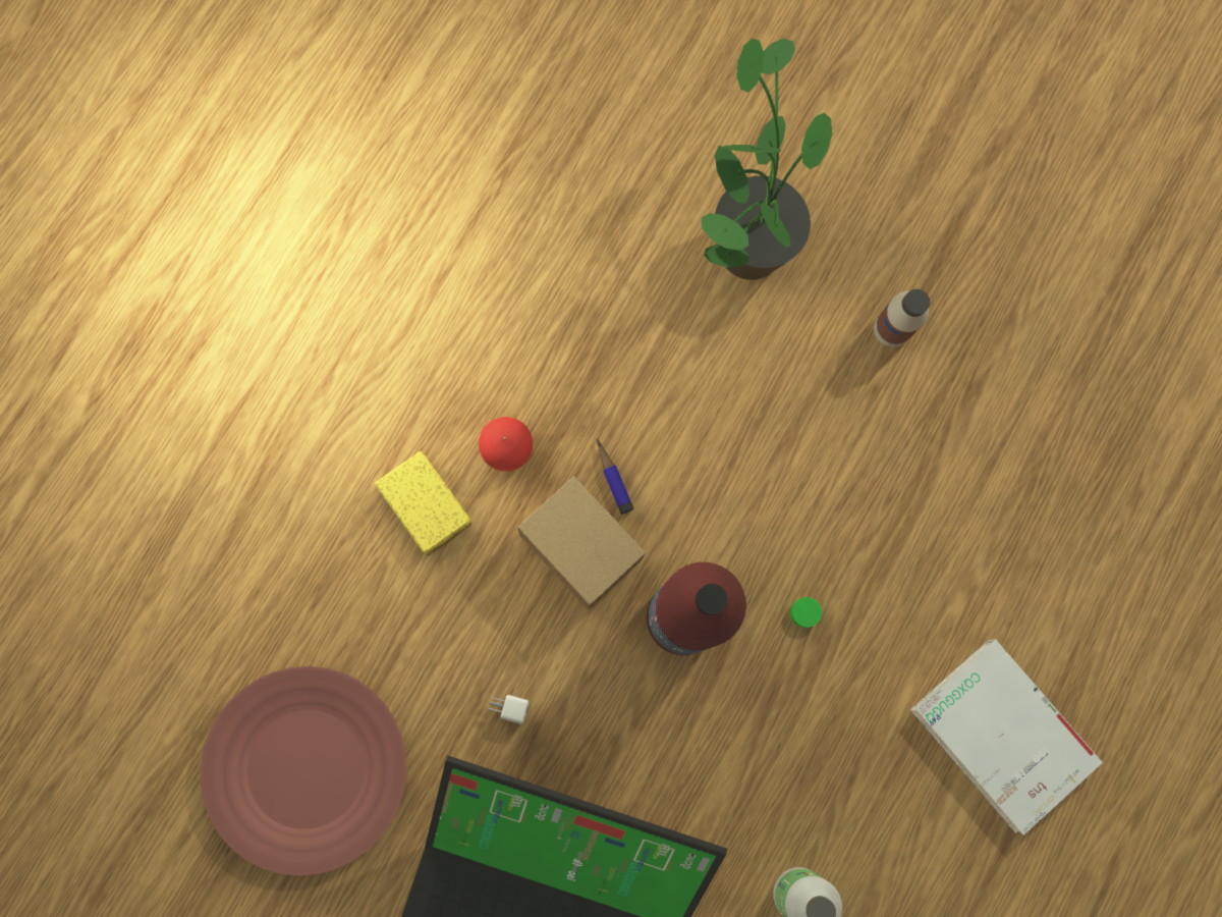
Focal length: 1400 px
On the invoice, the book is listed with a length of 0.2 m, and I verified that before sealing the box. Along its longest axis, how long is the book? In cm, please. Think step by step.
True size ≈ 20.0 cm (from the question)
So the length is 20.0 cm.
